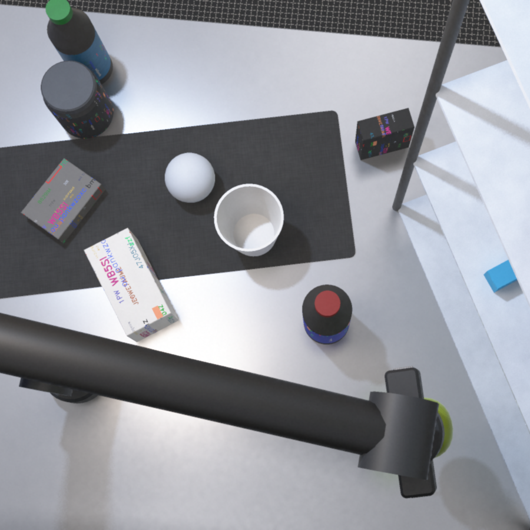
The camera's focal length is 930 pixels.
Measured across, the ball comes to 65 millimetres.
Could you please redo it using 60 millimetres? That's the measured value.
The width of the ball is 60 millimetres.
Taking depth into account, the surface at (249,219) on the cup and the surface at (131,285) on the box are 175 millimetres apart.
